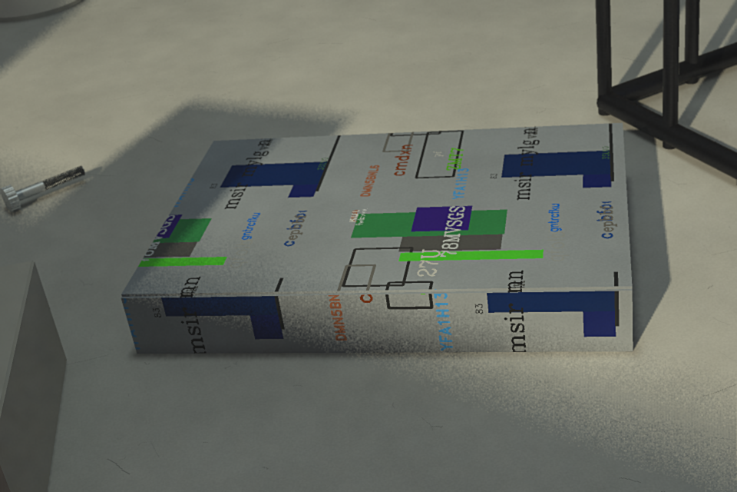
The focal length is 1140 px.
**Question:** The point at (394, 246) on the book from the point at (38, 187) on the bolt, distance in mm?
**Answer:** 202

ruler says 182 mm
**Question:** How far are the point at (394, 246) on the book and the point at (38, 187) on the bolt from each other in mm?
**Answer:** 182

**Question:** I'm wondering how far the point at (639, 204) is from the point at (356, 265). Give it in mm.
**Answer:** 117

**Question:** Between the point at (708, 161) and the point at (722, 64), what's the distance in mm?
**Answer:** 90

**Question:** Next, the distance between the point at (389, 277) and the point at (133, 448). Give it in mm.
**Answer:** 91

